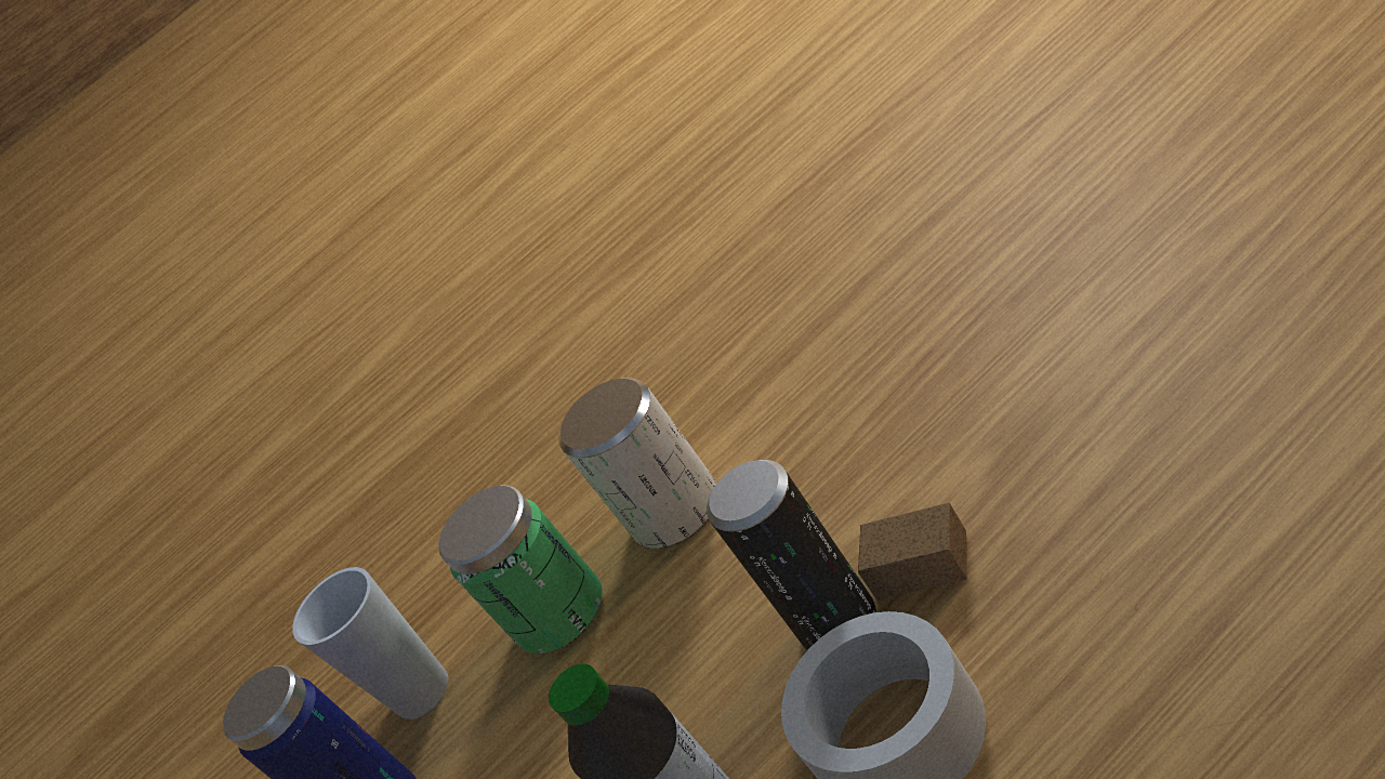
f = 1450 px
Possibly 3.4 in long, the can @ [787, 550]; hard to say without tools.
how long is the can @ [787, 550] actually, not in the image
Somewhere around 4.6 in.

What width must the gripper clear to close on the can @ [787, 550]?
Somewhere near 2 in.

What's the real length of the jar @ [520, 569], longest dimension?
I'd say 4.9 in.

